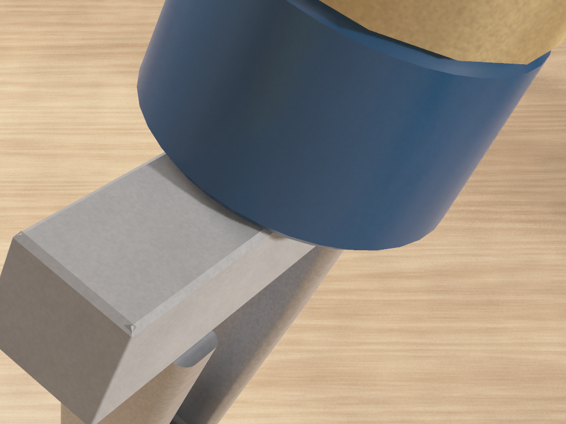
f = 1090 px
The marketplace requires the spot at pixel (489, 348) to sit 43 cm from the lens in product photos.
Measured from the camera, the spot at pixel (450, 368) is 45 cm away.
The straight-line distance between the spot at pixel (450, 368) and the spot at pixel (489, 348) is 2 cm.
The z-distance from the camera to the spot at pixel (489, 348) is 46 cm.
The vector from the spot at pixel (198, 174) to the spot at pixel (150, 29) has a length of 45 cm.
